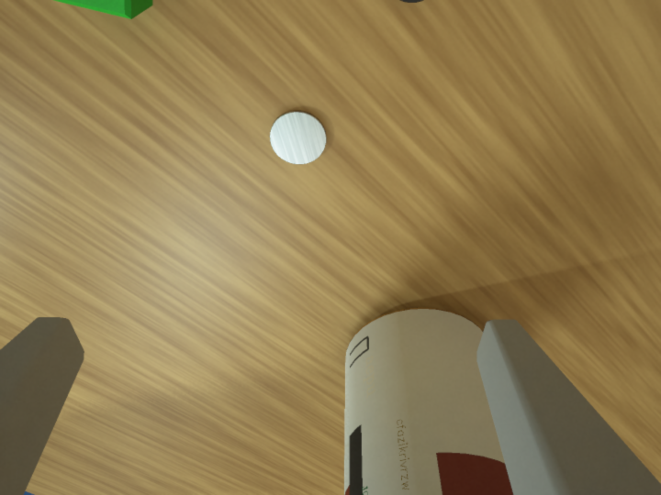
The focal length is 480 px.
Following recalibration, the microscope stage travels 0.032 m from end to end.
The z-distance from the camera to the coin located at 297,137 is 0.179 m.
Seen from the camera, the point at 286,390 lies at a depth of 0.277 m.
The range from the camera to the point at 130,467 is 0.339 m.
